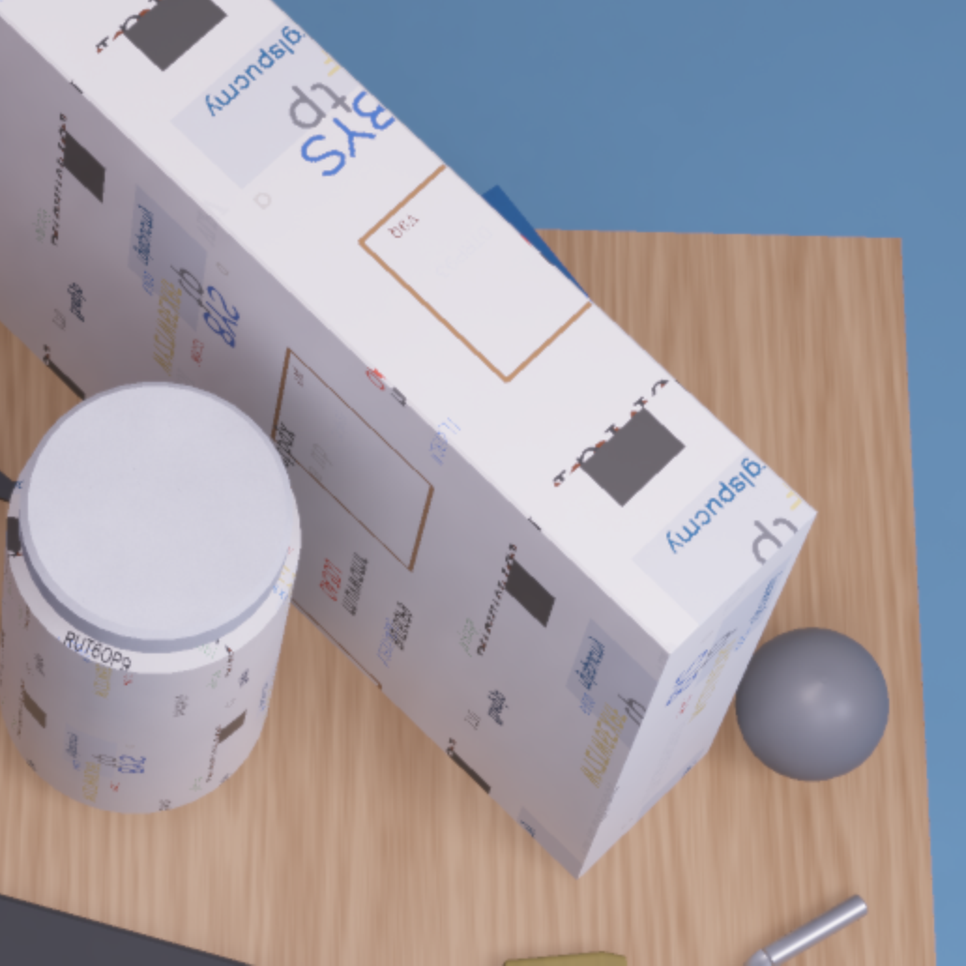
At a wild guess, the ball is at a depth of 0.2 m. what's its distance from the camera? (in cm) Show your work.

Real span ≈ 4.2 cm
Opposite edges: (736, 704), (888, 704)
Apparent span = 888 - 736 = 152 px
Focal length ≈ 5470 px
Distance from the camera = focal length × real span / apparent span = 5470 × 4.2 / 152 = 151.1 cm
